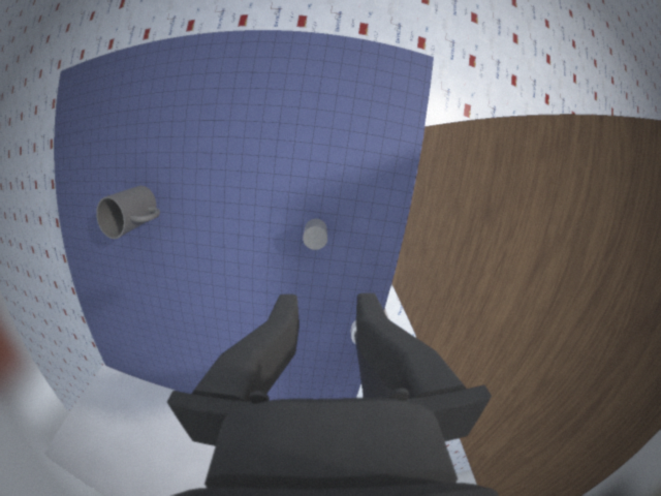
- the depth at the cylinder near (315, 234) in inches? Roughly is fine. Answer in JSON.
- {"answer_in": 16}
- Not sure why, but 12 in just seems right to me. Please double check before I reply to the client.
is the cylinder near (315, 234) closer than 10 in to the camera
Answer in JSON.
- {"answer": false}
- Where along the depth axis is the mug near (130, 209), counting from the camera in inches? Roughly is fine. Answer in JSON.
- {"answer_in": 14}
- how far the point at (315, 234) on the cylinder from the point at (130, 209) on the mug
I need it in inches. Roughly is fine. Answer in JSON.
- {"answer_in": 13}
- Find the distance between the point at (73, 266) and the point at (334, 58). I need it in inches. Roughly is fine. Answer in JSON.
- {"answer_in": 31}
